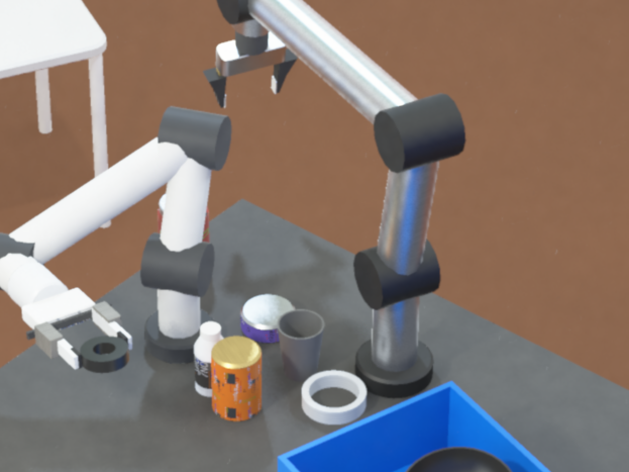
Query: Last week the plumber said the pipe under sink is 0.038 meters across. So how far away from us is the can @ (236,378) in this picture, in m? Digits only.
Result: 3.9
